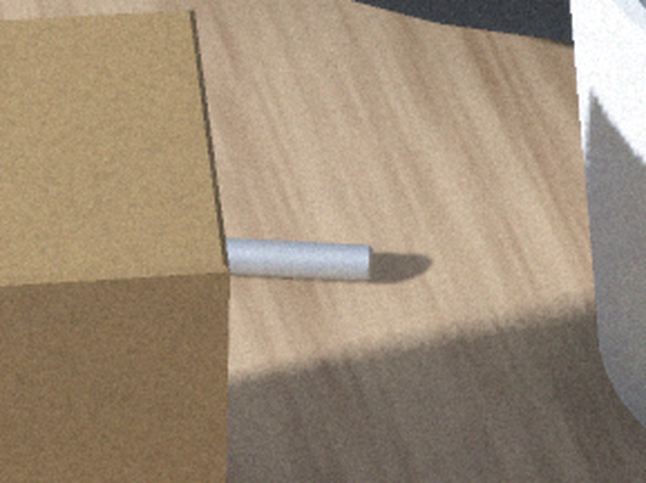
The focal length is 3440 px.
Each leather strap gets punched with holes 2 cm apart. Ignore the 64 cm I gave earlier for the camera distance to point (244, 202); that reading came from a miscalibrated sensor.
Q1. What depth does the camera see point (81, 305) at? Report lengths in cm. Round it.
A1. 41

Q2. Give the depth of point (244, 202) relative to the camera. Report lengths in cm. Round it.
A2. 55

